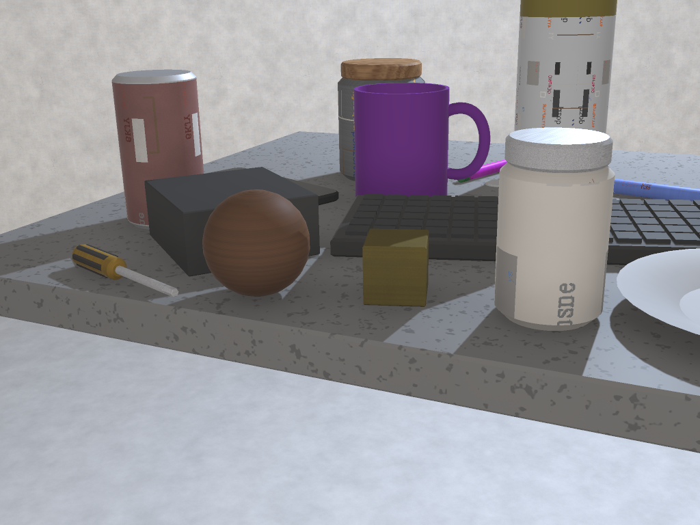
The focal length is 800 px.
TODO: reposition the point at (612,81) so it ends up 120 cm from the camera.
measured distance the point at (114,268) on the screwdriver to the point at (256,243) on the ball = 12.1 cm
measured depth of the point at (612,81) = 318.2 cm
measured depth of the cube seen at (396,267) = 47.8 cm
